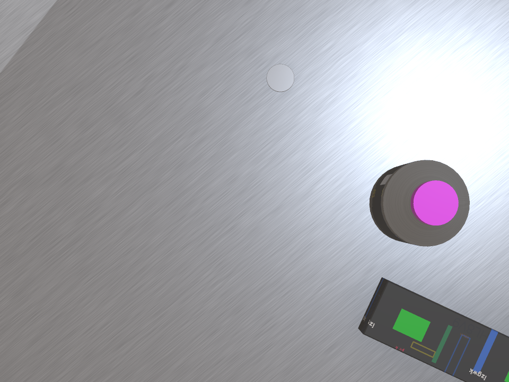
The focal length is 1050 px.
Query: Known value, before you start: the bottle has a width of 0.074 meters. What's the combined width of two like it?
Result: 0.148 meters.
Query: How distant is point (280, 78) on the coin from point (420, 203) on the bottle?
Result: 0.226 meters.
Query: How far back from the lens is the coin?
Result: 1.02 meters.
